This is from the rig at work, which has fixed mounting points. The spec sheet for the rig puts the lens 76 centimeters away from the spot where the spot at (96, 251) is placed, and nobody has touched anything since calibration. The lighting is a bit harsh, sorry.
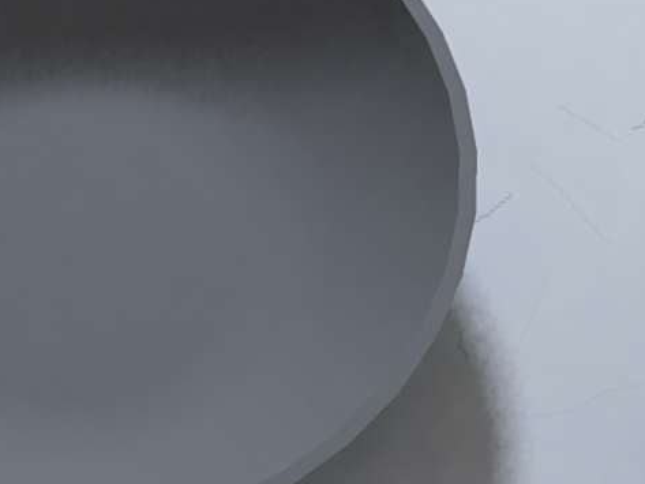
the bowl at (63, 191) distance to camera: 77 centimeters
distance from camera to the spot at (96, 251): 76 centimeters
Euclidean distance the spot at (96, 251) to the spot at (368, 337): 5 centimeters
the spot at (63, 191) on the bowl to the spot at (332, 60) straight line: 5 centimeters
